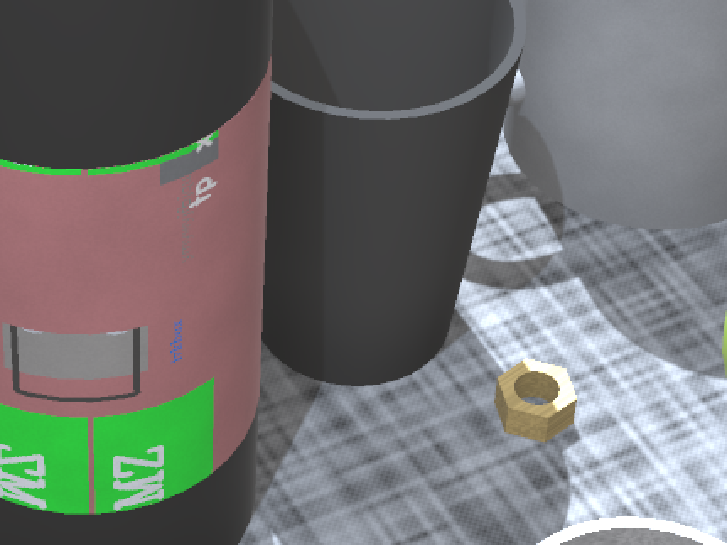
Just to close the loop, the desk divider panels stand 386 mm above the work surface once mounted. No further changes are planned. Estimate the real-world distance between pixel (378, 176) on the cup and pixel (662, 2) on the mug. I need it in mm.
109
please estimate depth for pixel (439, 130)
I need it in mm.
697
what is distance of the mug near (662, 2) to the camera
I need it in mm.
764
